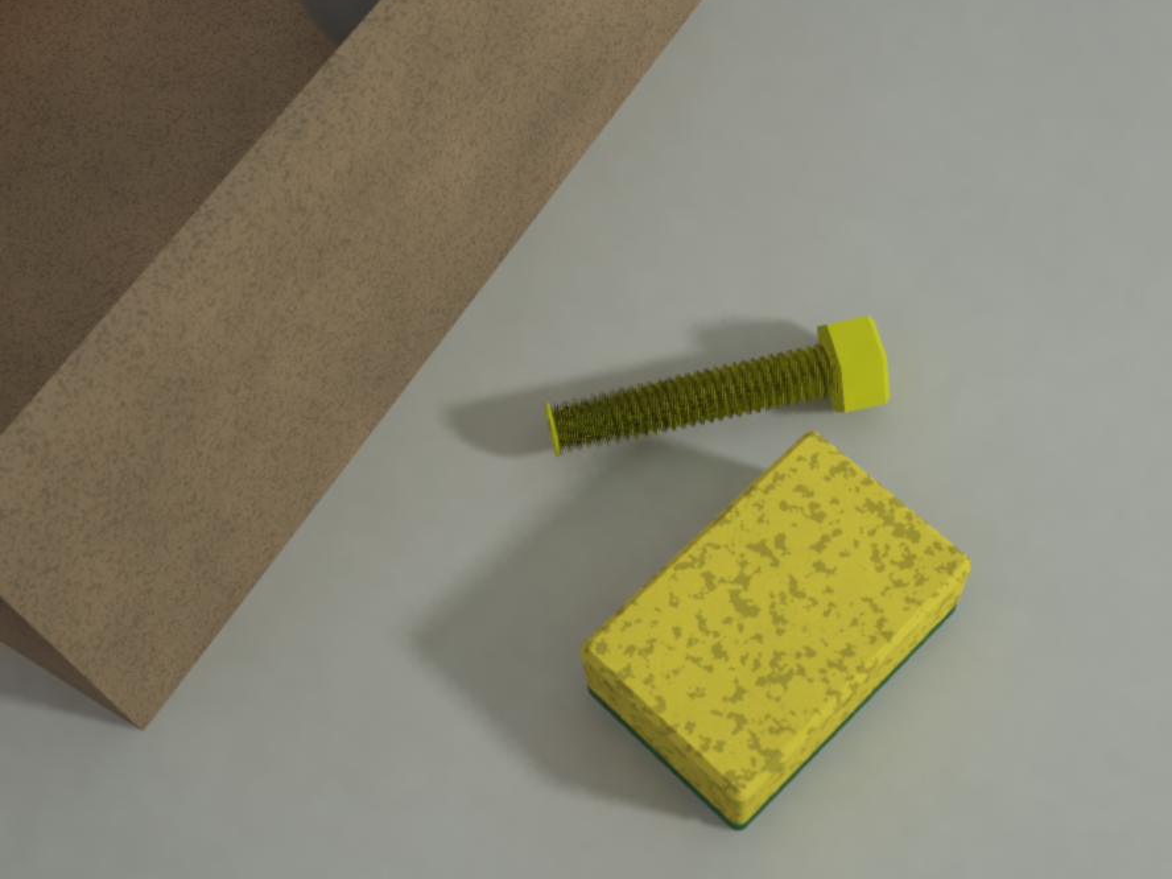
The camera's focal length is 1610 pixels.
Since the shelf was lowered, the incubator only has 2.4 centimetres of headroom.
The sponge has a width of 6 centimetres.
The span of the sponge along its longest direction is 9 centimetres.
